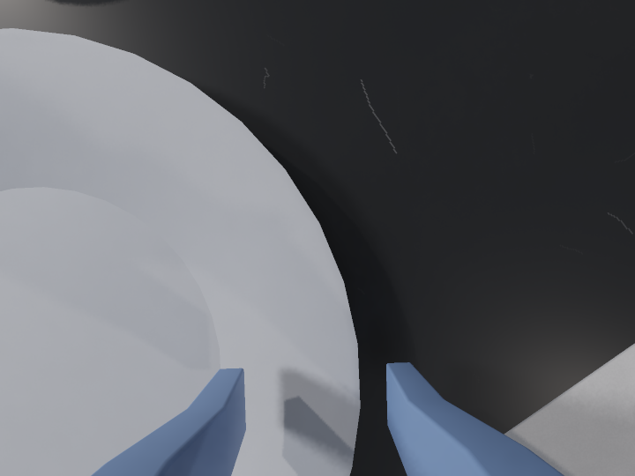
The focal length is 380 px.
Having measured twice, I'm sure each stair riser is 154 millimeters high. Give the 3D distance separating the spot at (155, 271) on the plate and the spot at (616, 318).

Roughly 187 millimeters

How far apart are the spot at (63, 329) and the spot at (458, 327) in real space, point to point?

Roughly 162 millimeters

